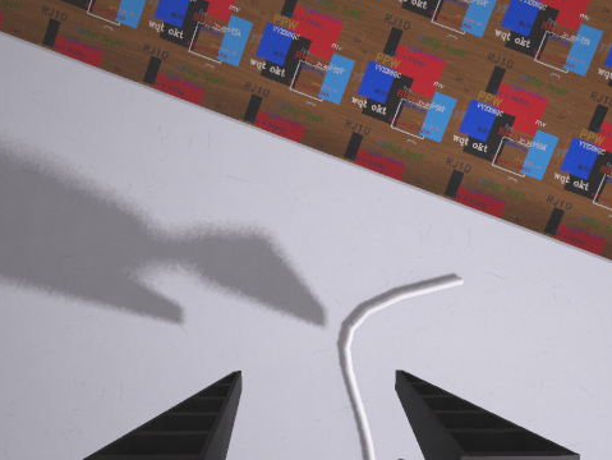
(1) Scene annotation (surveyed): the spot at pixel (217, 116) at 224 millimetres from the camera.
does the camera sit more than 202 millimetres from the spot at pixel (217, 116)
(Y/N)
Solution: Y.
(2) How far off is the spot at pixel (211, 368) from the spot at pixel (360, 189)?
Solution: Approximately 162 millimetres.
